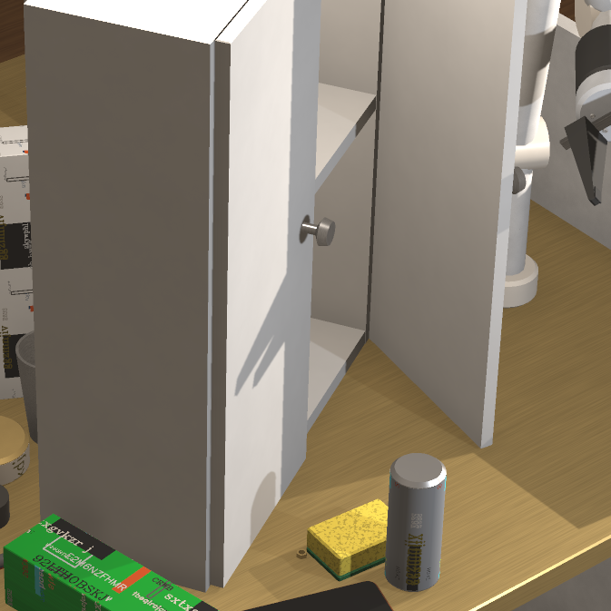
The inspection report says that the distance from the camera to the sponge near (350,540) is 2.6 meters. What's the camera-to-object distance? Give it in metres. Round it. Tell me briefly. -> I'll go with the given 2.6 meters.
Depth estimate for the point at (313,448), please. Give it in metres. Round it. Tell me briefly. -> The camera is 2.8 meters from the point at (313,448).
